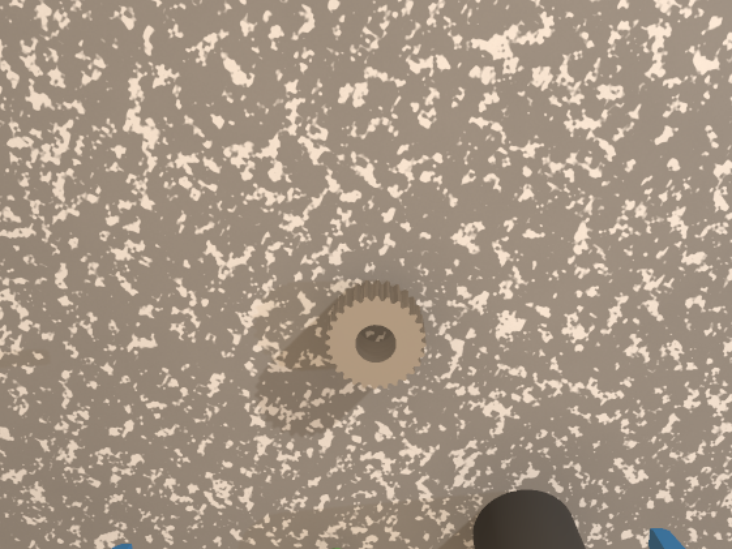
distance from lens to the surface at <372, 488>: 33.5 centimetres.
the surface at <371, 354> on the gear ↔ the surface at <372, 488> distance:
8.3 centimetres
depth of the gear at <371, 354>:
29.6 centimetres
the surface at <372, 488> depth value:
33.5 centimetres
